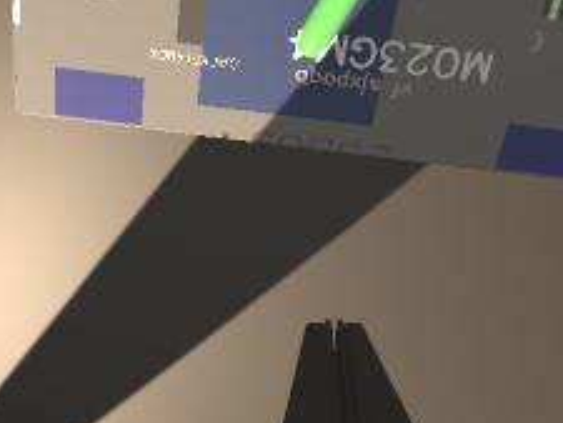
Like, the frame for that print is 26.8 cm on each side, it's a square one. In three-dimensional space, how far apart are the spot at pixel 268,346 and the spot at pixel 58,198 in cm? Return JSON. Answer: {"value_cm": 14}
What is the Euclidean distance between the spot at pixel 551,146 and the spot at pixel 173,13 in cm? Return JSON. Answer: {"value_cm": 14}
